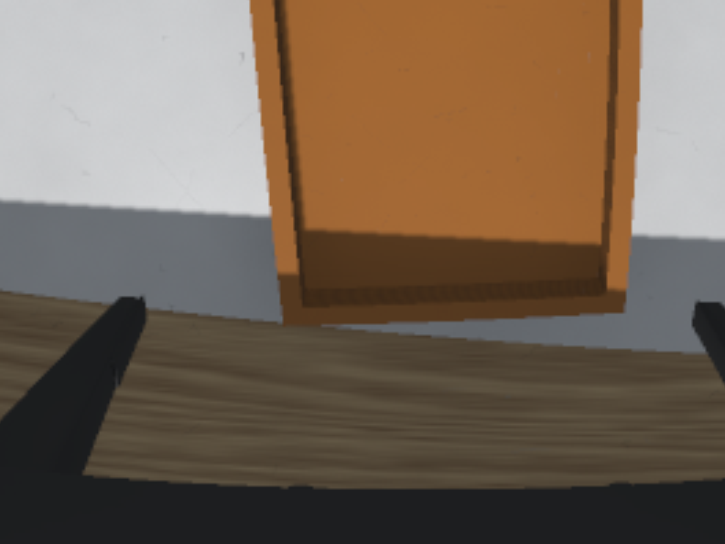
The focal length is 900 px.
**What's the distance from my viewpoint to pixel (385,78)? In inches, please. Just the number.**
10.6

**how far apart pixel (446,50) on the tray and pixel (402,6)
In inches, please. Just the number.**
0.8

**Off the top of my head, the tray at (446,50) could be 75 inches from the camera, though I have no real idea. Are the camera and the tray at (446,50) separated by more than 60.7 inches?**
Nope

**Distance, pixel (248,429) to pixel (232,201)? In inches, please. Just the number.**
3.8

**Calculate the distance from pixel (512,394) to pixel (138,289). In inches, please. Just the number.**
5.6

